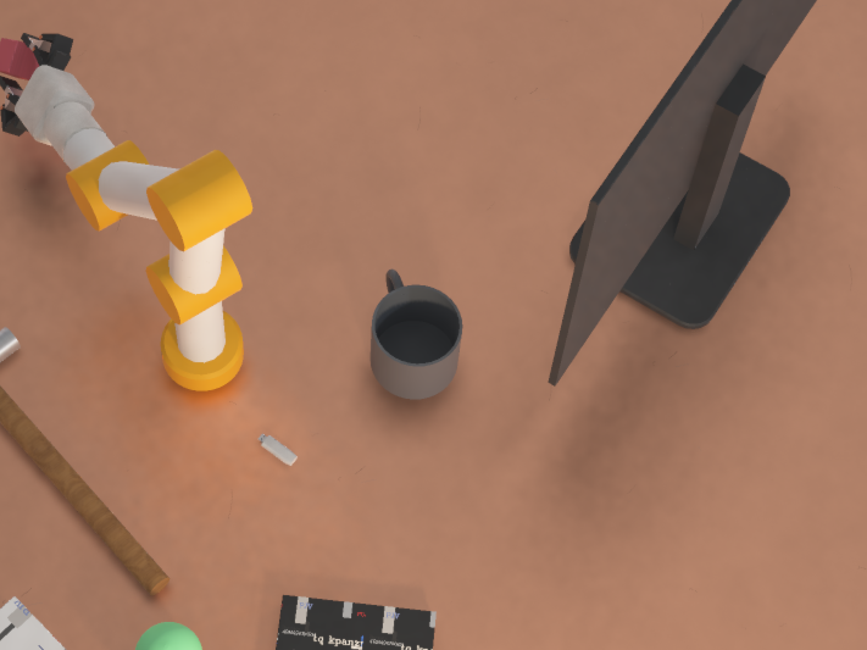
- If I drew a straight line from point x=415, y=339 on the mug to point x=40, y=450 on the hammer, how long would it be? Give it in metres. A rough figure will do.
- approximately 0.4 m
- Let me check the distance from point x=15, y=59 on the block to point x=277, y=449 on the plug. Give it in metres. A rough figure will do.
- approximately 0.5 m
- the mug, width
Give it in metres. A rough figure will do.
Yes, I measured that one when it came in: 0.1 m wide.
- 0.1 m
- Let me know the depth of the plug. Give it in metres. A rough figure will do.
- approximately 2.2 m
